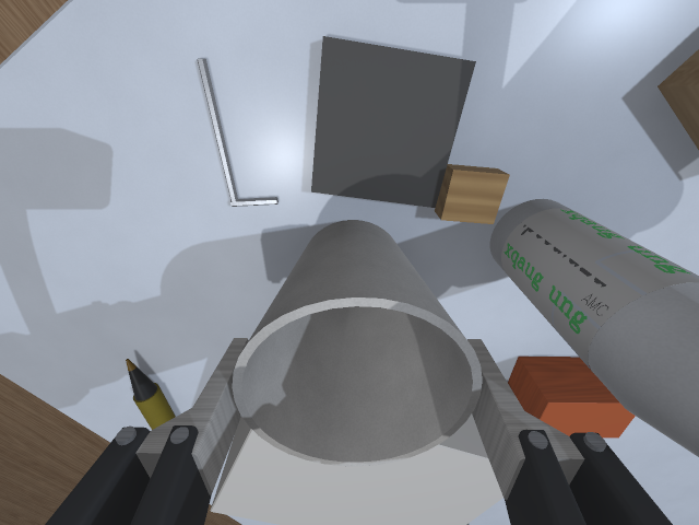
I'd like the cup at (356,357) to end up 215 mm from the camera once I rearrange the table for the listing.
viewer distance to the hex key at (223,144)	144 mm.
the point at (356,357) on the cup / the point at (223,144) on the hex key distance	122 mm.
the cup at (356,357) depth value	159 mm.
